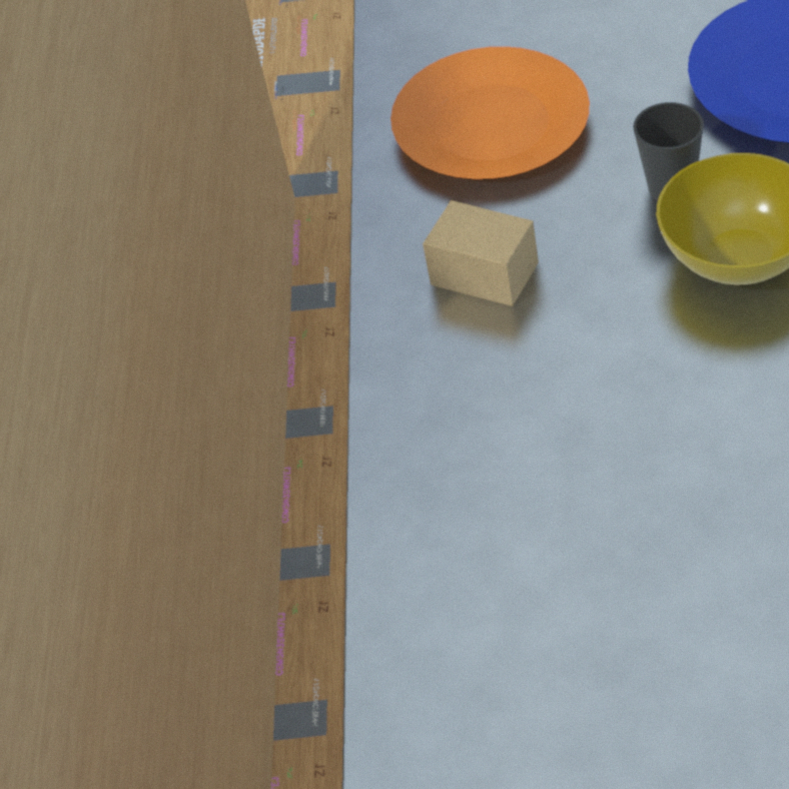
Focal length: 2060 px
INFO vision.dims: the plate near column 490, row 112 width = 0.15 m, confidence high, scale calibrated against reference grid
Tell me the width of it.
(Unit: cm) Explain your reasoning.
Physical span = 15.0 cm (given)
There's nothing to calculate: the width is 15.0 cm.
